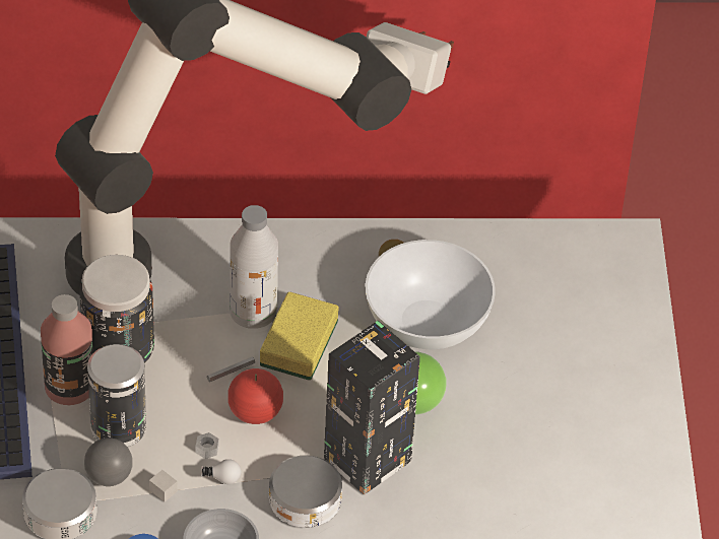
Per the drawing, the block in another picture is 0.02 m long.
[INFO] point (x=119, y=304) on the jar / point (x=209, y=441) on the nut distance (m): 0.2
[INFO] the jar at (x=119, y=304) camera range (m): 3.38
